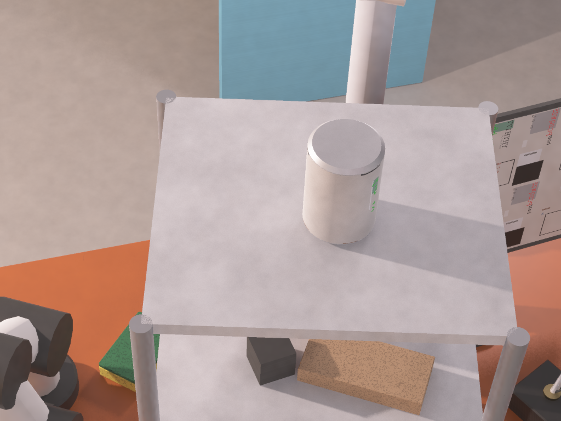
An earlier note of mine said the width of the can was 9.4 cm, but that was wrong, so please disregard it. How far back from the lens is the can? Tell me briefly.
115.9 cm or so.

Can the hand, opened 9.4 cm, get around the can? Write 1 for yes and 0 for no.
1

